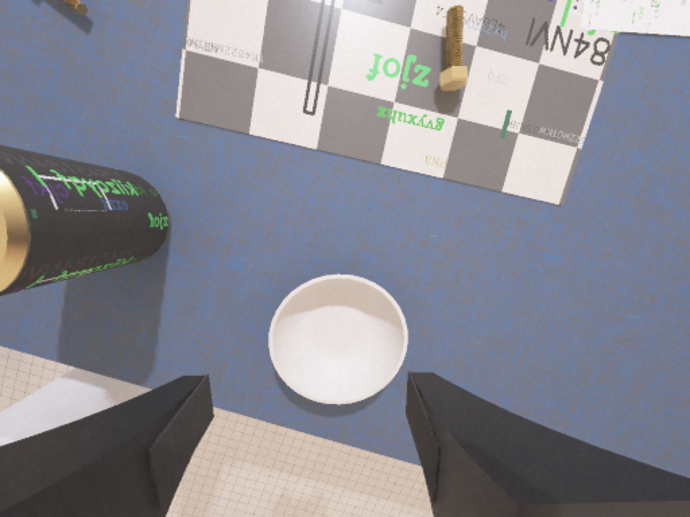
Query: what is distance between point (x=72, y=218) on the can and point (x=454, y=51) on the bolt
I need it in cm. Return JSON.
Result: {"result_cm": 26.4}
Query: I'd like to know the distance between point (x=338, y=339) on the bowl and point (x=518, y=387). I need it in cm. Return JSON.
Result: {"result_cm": 18.7}
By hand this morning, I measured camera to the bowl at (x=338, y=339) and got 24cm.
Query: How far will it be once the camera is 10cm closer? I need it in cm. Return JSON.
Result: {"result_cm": 14}
